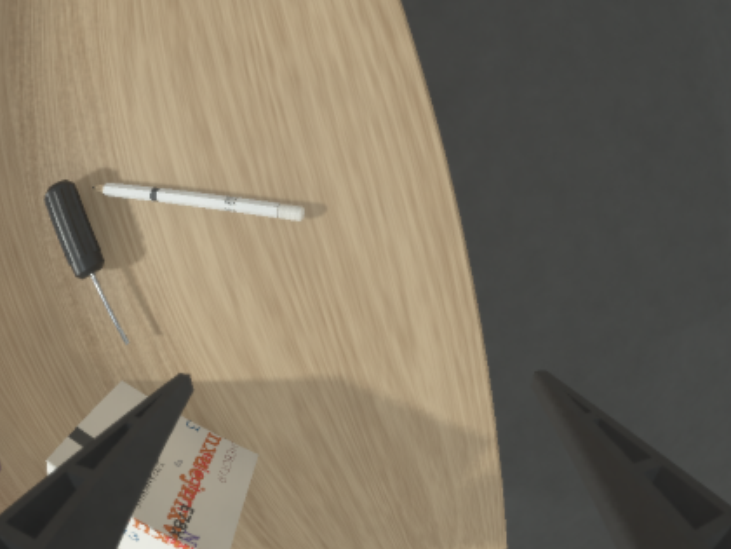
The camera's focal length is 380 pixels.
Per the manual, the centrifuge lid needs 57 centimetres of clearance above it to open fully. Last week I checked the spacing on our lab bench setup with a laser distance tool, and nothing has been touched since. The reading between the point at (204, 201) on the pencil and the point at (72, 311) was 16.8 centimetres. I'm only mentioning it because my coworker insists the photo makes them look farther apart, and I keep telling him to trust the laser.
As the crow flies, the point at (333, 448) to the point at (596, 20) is 145.7 centimetres.
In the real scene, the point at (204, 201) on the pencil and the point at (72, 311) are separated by 16.8 centimetres, point to point.
